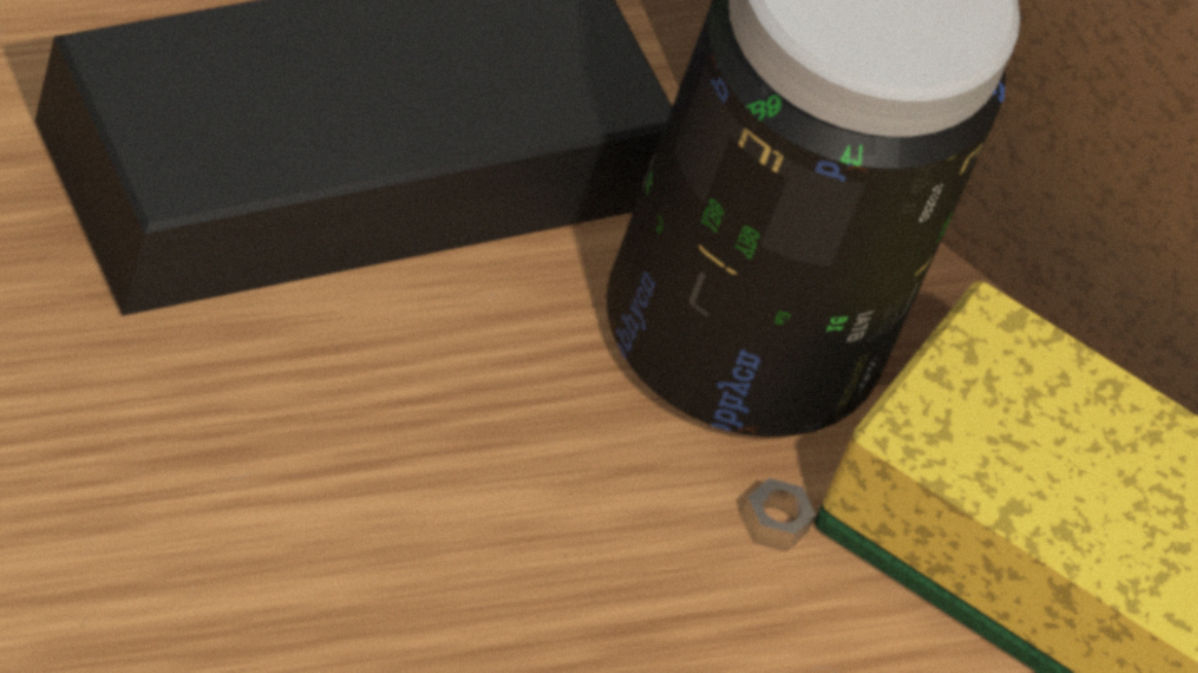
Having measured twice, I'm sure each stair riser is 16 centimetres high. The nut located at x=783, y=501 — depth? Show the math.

Real size: about 1.4 cm
Edge pixels: (745, 506), (810, 523)
Size in pixels = sqrt((810 - 745)^2 + (523 - 506)^2) = 67 px
Focal length: about 5190 px
Depth = focal length * real size / size in pixels = 5190 * 1.4 / 67 = 108.4 cm
